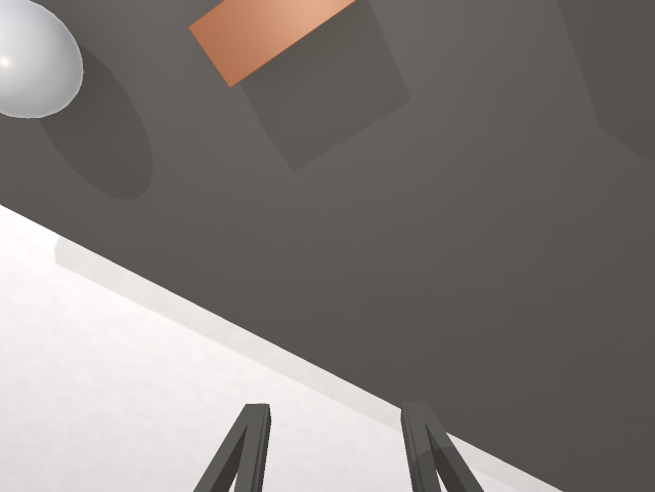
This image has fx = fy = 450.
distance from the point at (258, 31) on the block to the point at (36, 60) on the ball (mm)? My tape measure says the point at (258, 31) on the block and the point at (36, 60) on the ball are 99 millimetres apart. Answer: 99 millimetres
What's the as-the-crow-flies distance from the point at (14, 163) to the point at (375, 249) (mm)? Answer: 227 millimetres
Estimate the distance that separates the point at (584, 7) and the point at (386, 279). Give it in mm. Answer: 188 millimetres
